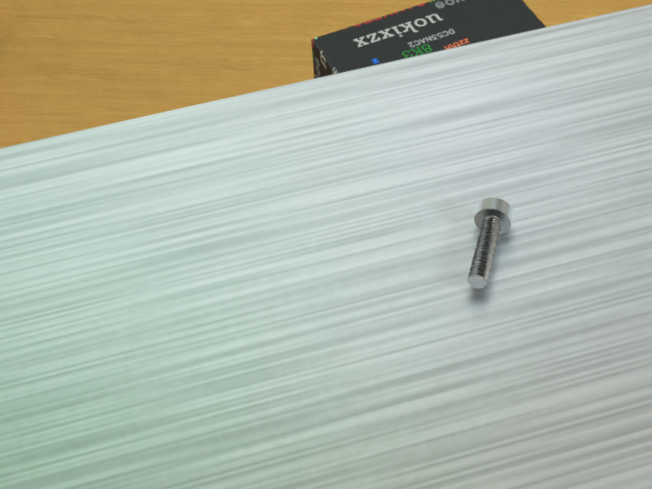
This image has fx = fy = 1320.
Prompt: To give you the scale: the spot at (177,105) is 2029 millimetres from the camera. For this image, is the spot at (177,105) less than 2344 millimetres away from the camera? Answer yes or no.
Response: Yes

